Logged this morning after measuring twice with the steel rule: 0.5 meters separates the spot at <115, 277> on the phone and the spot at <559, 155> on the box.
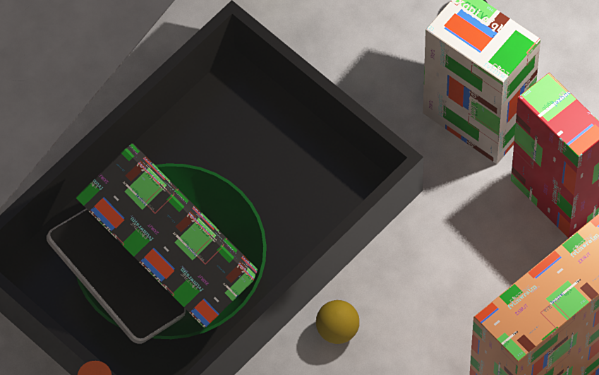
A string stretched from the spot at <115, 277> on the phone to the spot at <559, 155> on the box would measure 0.5 meters.
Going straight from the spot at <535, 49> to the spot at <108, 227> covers 0.5 meters.
